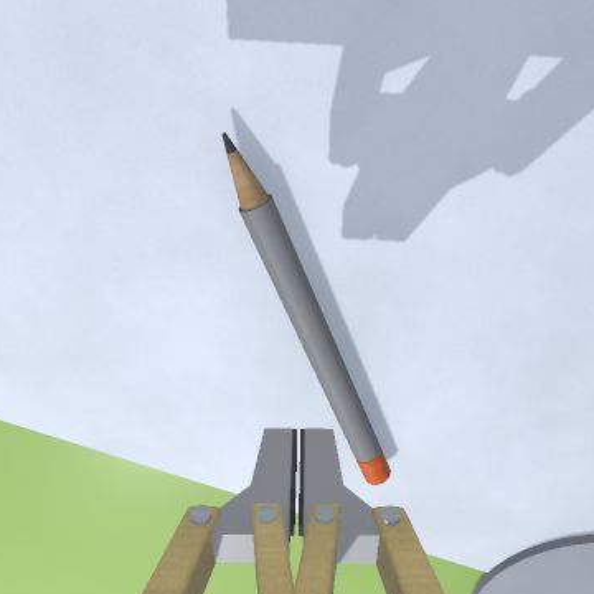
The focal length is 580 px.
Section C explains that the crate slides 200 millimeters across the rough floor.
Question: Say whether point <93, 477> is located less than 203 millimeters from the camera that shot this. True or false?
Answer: False

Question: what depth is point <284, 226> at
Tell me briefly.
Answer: The z-distance from the camera to point <284, 226> is 175 millimeters.

